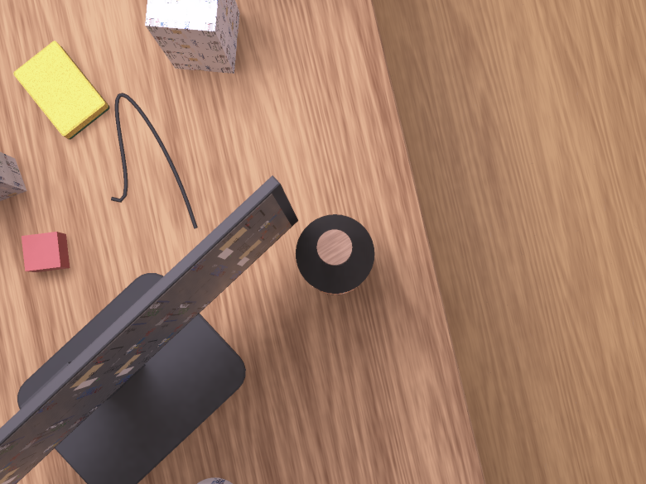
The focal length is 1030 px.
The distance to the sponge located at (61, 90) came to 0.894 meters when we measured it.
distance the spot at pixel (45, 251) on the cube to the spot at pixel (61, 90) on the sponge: 0.14 meters.
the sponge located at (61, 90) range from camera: 0.894 meters.
